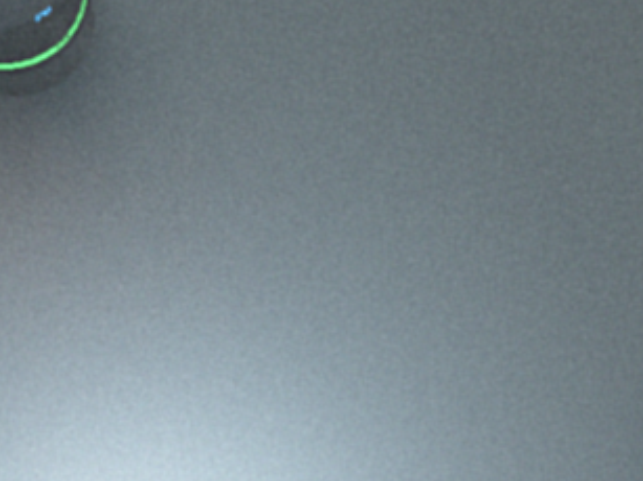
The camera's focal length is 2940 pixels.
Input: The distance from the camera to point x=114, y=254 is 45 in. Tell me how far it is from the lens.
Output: 45 in
